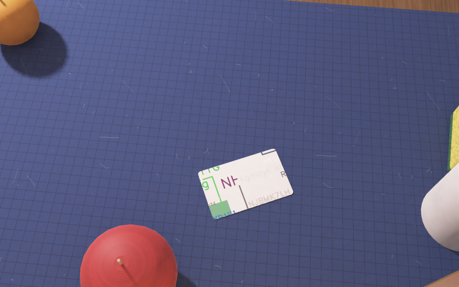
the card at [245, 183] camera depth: 20.1 inches
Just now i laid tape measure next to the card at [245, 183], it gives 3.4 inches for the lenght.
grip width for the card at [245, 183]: 2.1 inches
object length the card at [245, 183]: 3.4 inches
